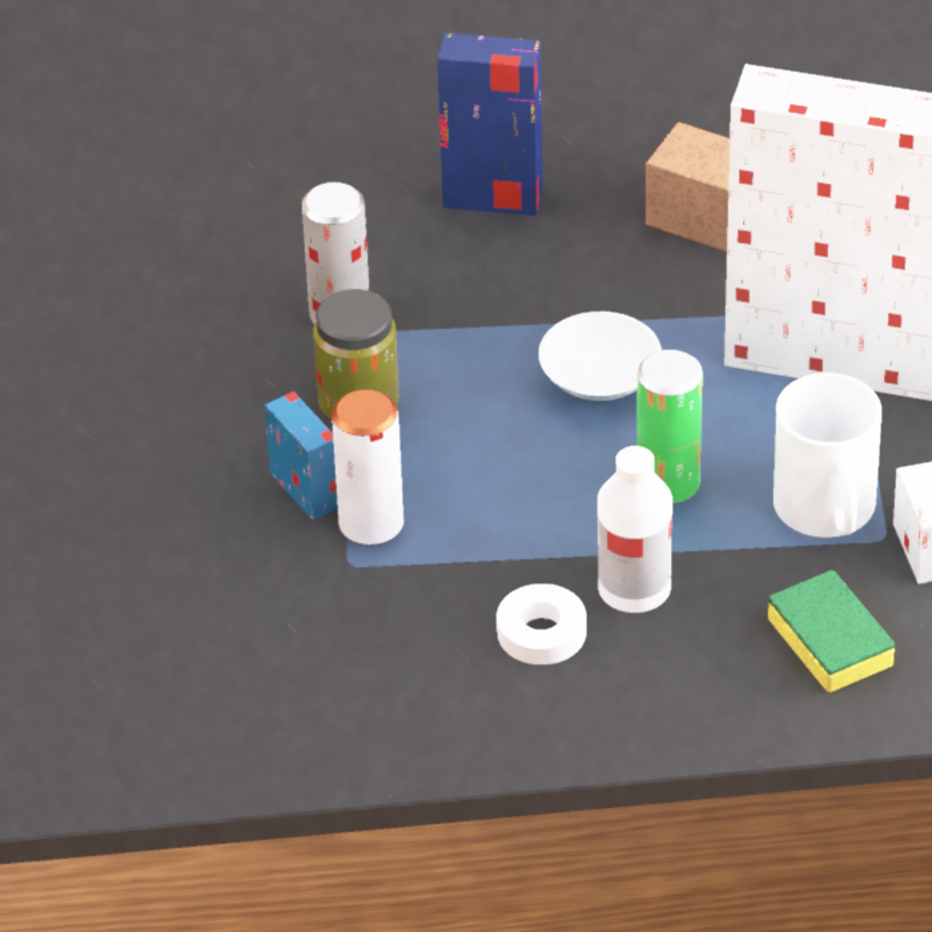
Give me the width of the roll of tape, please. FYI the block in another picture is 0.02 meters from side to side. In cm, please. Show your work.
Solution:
Depth ≈ 335.8 cm
Opposite edges: (498, 624), (585, 624)
Apparent size = 585 − 498 = 87 px
Focal length ≈ 4170 px
Real size = depth × apparent size ÷ focal length = 335.8 × 87 ÷ 4170 = 7.0 cm
